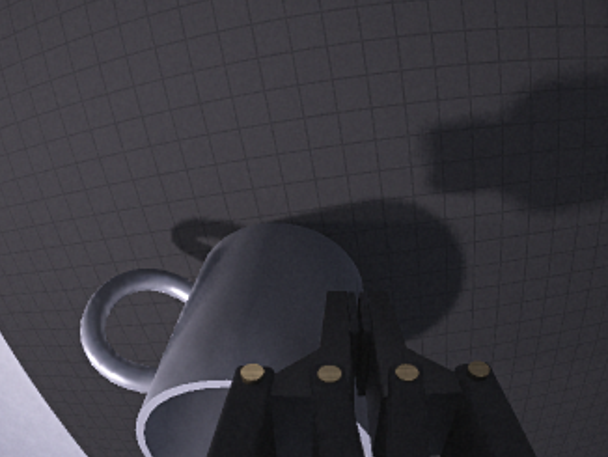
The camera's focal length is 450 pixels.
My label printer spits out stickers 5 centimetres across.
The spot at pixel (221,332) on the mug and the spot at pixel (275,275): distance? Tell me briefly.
That's roughly 3.6 centimetres.
